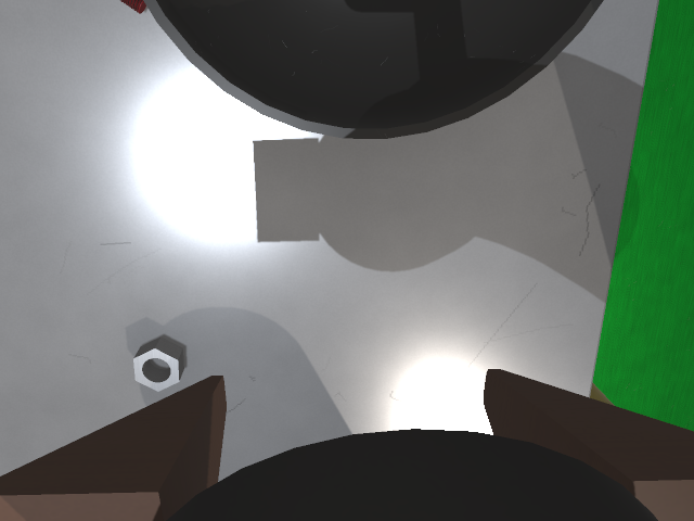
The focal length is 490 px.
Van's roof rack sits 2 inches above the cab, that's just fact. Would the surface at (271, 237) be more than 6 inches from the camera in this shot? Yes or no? yes
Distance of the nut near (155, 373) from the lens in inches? 8.4 inches
